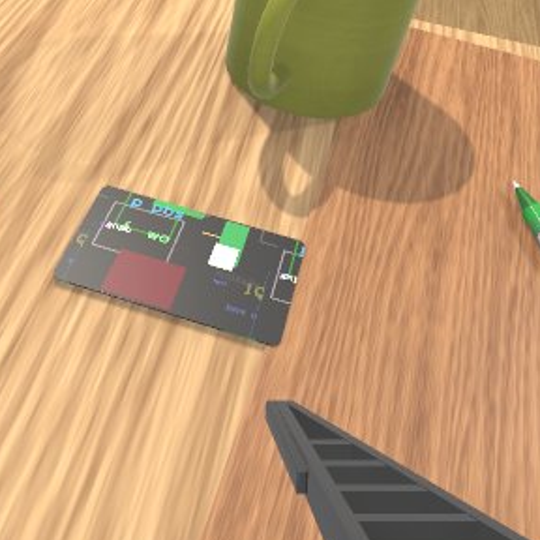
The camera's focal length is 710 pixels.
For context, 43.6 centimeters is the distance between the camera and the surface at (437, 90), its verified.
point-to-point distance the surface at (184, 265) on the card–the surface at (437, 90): 21.6 centimeters
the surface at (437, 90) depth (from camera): 43.6 centimeters
